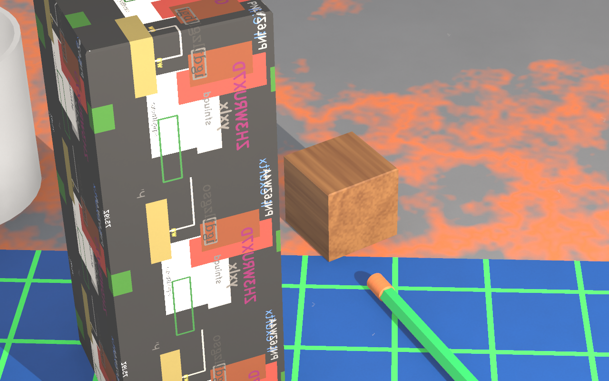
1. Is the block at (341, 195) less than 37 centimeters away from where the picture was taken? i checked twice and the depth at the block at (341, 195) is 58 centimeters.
nope
